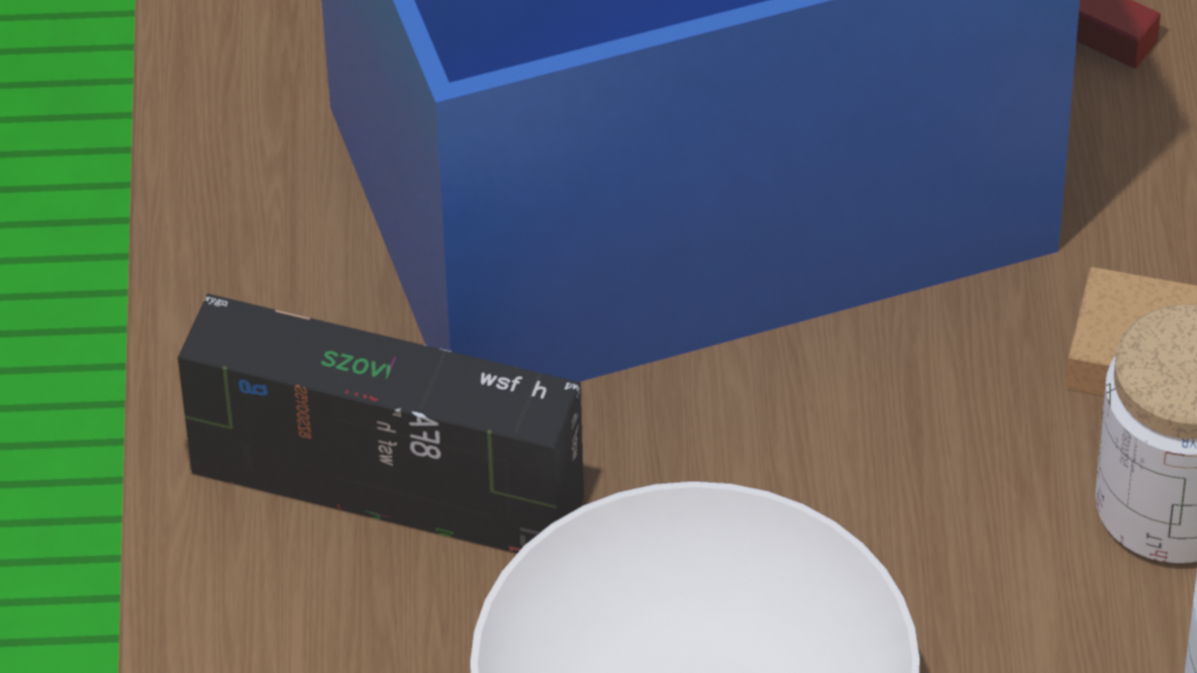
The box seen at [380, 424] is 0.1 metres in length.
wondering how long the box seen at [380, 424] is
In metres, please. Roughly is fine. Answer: Along its longest axis, the box seen at [380, 424] measures 0.1 metres.
